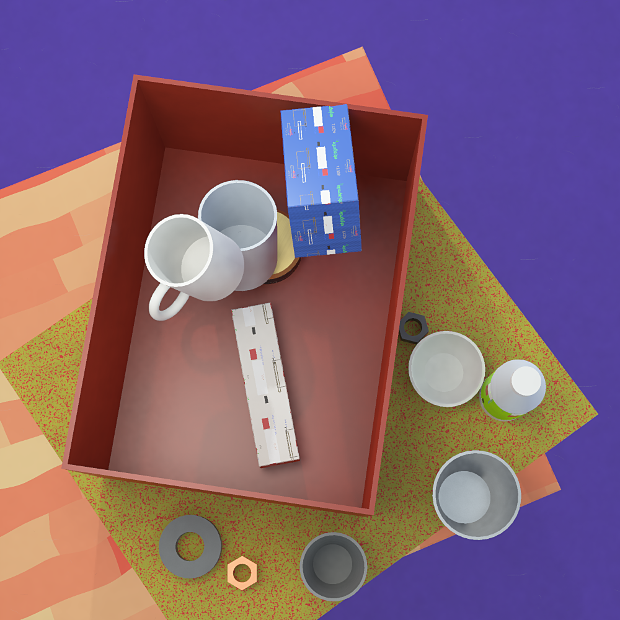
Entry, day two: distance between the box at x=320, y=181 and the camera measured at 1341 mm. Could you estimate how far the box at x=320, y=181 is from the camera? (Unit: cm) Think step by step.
Depth ≈ 134.1 cm, as given
Answer: 134.1 cm
